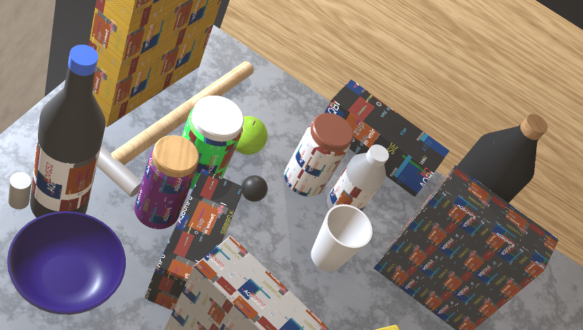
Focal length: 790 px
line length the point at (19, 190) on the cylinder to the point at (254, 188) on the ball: 12.9 in
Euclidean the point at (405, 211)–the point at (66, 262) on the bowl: 21.1 in
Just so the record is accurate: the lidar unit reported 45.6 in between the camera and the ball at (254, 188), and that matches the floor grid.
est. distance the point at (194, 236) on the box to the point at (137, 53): 10.7 in
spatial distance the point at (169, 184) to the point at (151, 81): 9.5 in
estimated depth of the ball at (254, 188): 45.6 in
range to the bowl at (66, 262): 40.6 in
